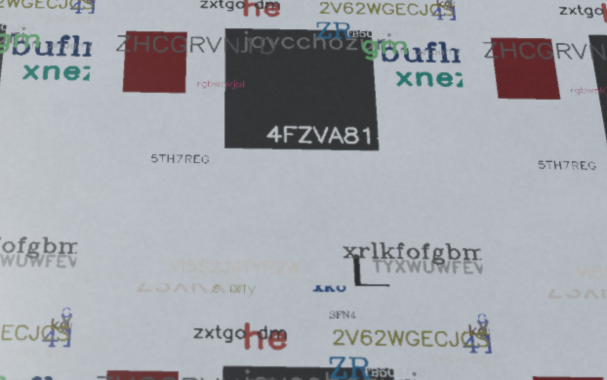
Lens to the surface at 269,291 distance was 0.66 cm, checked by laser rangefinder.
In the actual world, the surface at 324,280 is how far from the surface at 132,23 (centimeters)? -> 5.4 cm
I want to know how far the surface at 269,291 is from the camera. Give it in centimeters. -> About 19.5 cm, going by the photo. Is 0.66 cm a typo?
